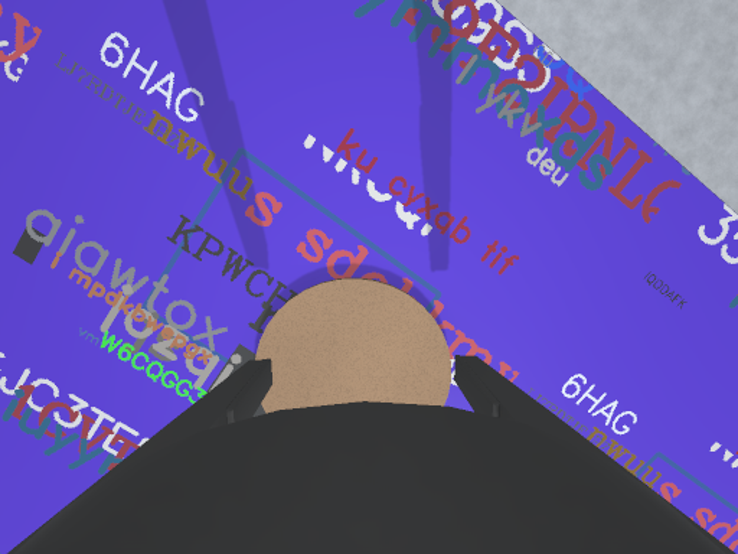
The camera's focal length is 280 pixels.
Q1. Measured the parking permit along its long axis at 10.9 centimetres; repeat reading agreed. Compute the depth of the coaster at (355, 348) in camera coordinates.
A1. Around 13.6 centimetres

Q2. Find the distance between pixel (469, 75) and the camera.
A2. Around 12.1 centimetres

